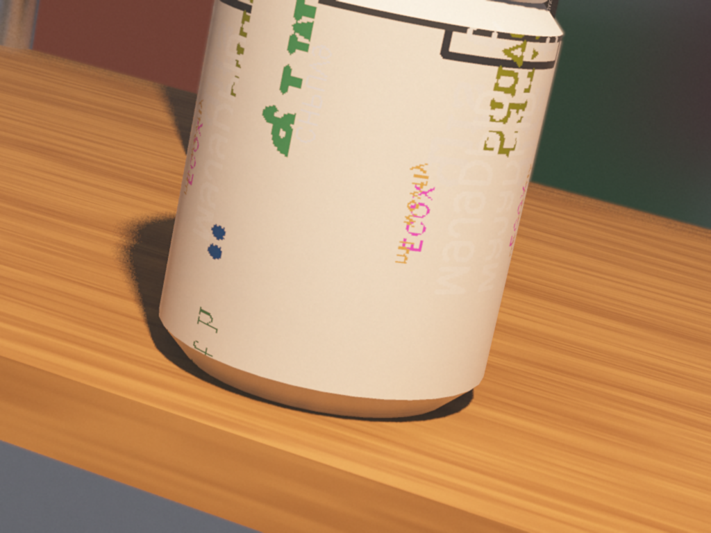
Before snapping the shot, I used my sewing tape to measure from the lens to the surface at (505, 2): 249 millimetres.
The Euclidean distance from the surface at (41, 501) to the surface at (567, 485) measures 2333 millimetres.
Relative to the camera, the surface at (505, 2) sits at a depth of 249 millimetres.
